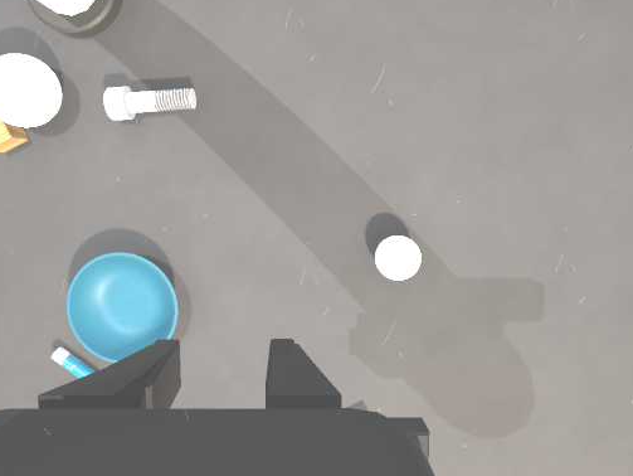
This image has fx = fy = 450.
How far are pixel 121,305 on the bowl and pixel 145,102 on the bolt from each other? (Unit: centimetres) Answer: 20.7 centimeters or so.
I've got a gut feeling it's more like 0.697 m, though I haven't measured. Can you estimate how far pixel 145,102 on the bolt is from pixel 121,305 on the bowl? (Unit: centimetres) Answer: Straight line: 20.7 centimeters.
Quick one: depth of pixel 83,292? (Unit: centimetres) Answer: Depth: 44.2 centimeters.
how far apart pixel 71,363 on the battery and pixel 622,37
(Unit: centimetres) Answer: approx 62.5 centimeters
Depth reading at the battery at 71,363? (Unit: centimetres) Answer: It's about 45.5 centimeters away.
